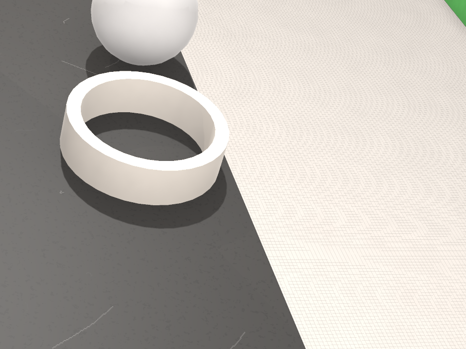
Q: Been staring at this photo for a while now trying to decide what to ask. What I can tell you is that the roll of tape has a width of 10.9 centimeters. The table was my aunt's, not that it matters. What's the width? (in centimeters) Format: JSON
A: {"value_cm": 10.9}
